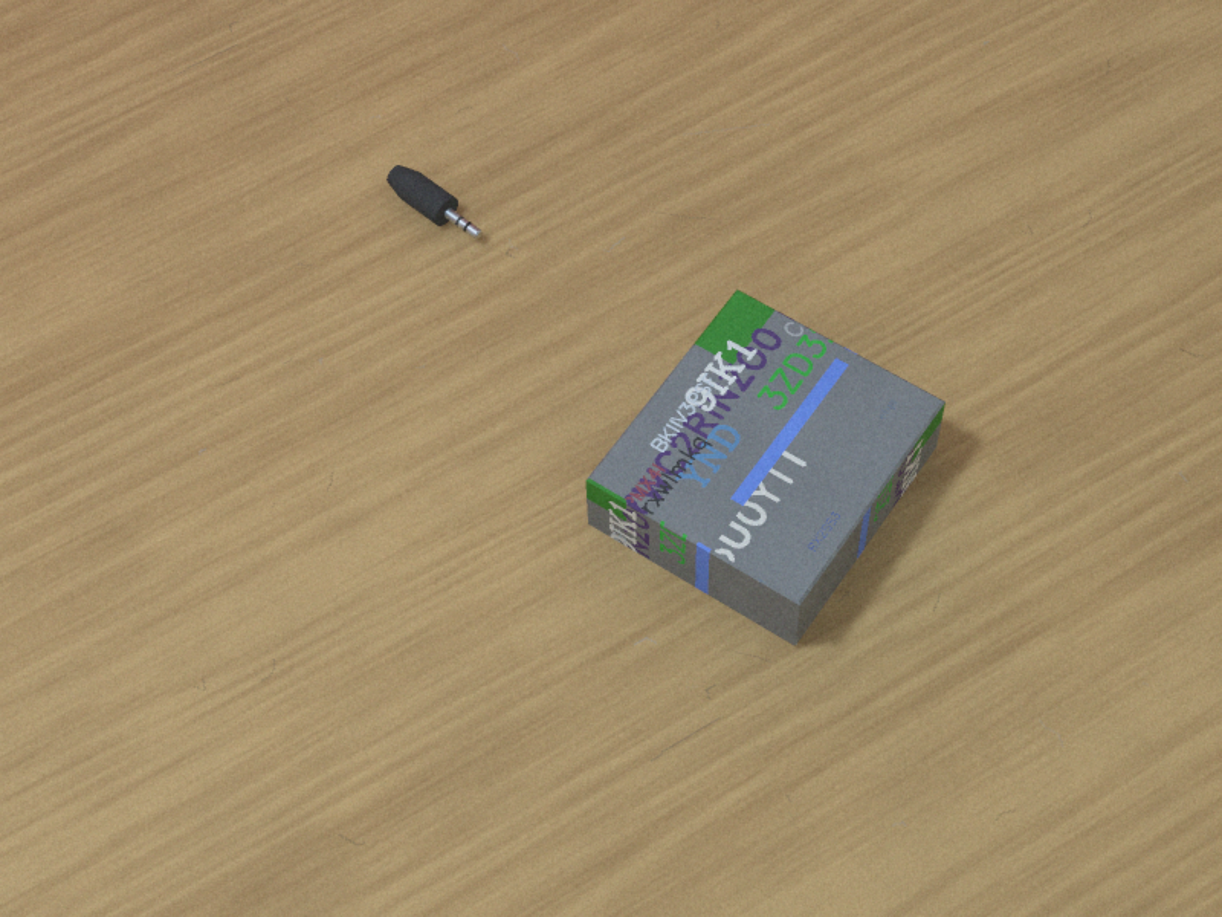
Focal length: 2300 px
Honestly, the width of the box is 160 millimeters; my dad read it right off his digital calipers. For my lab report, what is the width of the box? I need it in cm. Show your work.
Actual size ≈ 16.0 cm (as stated)
There's nothing to calculate: the width is 16.0 cm.
